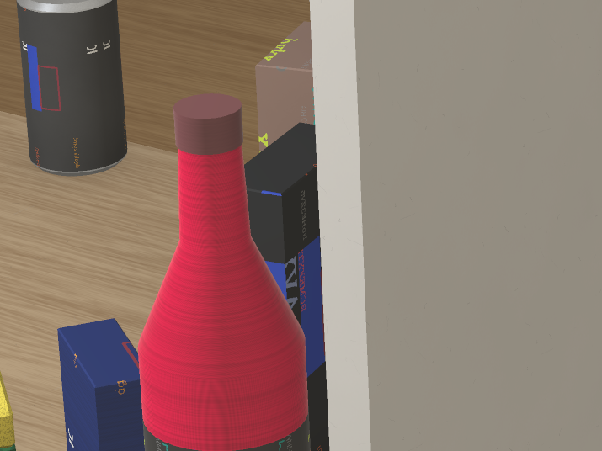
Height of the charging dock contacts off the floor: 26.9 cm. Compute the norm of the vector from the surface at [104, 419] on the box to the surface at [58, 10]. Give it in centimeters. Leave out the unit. 48.4
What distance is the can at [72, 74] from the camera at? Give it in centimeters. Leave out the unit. 205.1
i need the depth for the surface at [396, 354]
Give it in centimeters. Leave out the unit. 122.3
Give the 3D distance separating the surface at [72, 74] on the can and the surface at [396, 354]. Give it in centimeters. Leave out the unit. 86.2
